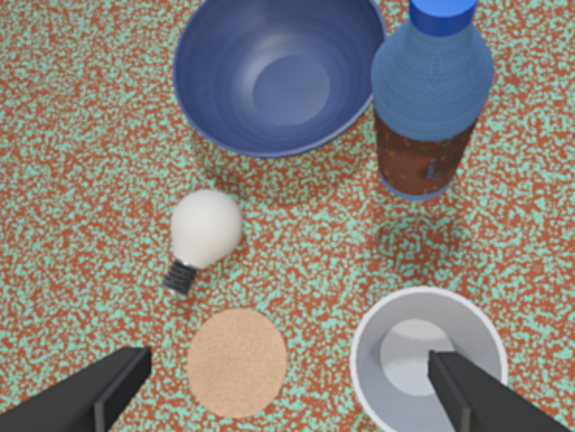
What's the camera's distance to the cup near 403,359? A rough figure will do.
33 cm

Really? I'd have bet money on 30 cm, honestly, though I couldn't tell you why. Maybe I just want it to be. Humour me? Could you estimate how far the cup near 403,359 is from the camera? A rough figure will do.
33 cm

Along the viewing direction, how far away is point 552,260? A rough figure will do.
33 cm

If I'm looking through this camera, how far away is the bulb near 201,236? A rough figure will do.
34 cm

